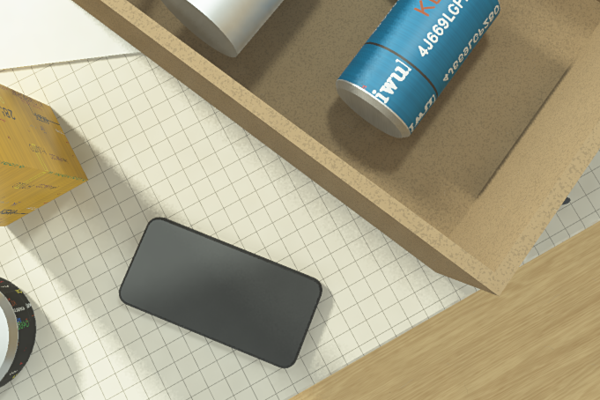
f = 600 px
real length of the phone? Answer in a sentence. The overall length of the phone works out to 14.1 centimeters.
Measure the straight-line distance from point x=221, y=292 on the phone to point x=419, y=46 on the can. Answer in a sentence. A straight line from point x=221, y=292 on the phone to point x=419, y=46 on the can would be 22.8 centimeters long.
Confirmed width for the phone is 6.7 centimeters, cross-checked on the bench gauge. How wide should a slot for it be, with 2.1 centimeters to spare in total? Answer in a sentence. Going by the figure you gave, it's 8.8 centimeters.
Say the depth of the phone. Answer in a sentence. Relative to the camera, the phone sits at a depth of 43.7 centimeters.
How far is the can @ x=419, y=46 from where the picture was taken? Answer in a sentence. The can @ x=419, y=46 is at a depth of 40.2 centimeters.
